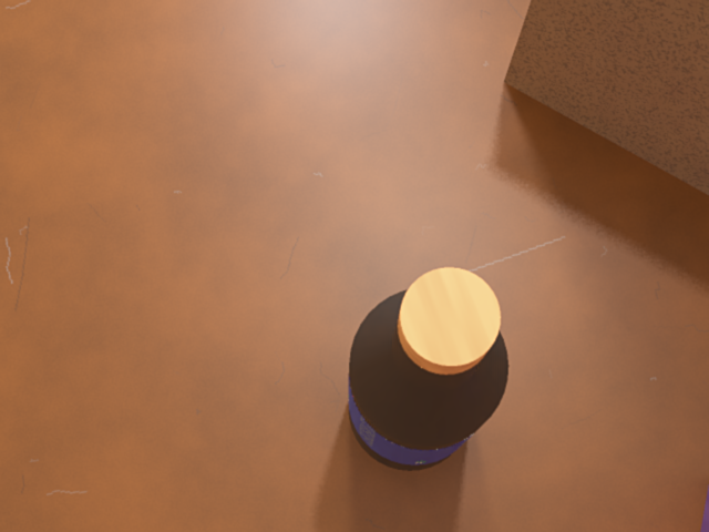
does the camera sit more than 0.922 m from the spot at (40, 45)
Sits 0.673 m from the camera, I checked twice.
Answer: No.
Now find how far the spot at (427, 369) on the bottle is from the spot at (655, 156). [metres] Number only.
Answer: 0.304
